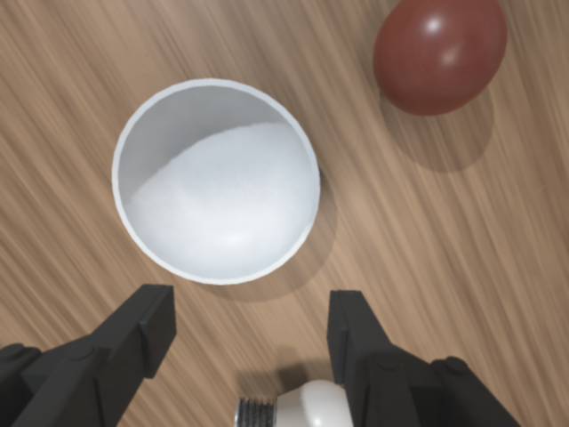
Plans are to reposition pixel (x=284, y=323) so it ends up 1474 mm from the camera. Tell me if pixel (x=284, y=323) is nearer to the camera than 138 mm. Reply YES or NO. NO
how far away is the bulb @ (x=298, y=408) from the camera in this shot Roughly 197 mm
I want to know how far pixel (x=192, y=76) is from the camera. Roughly 178 mm
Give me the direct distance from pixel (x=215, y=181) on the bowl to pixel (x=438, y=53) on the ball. Roughly 127 mm
